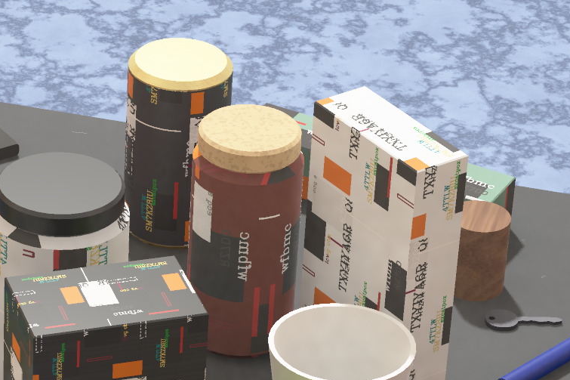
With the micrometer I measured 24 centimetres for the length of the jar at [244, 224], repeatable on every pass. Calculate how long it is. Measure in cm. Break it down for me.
Physical size = 24.0 cm (given)
So the length is 24.0 cm.
